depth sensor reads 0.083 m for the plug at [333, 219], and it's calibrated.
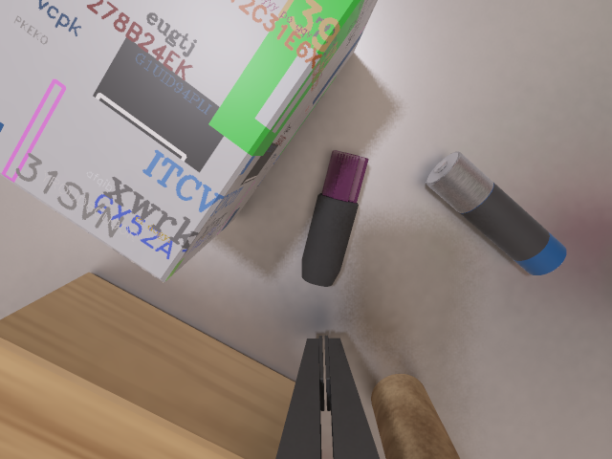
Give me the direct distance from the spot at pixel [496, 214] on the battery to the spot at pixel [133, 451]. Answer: 0.095 m
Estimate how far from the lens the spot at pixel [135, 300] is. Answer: 0.095 m from the camera.
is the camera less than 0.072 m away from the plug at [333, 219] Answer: no
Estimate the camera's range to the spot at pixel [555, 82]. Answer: That's 0.085 m.
